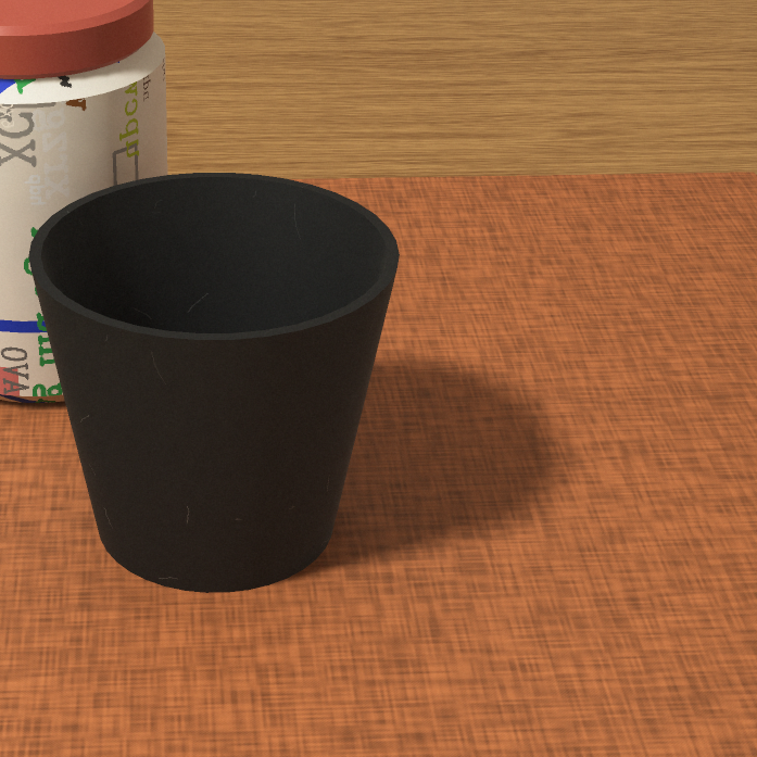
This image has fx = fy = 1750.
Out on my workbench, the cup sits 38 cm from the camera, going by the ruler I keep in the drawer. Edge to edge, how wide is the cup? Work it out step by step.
Distance from the camera ≈ 38.0 cm (given)
Endpoints: (68, 416), (379, 337)
Apparent size = √((379 − 68)² + (416 − 337)²) = 321 px
Actual size = distance from the camera × apparent size / focal length = 38.0 × 321 / 1750 = 7.0 cm
